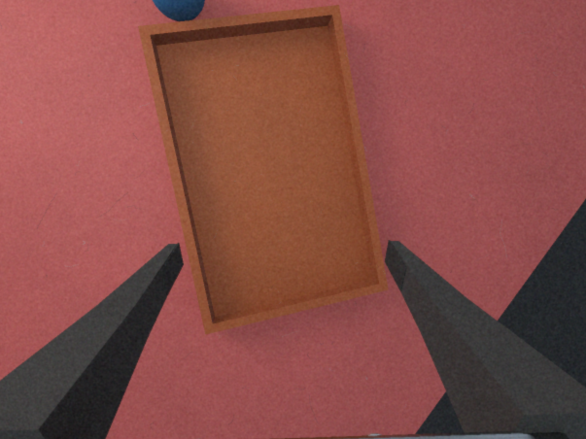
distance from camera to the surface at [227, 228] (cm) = 24
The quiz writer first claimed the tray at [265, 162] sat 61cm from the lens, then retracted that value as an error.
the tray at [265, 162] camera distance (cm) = 24.2
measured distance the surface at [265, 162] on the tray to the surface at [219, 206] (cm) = 5.3
